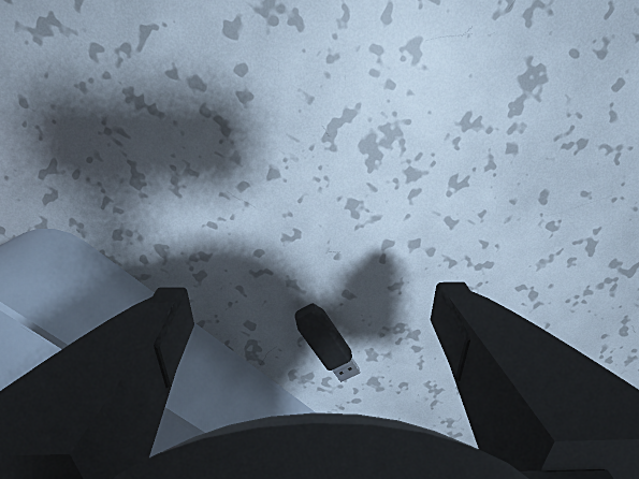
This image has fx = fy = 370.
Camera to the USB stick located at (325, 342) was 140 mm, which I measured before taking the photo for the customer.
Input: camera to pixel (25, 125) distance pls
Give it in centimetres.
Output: The depth is 11.4 cm.
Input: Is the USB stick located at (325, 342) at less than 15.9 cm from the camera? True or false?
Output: True
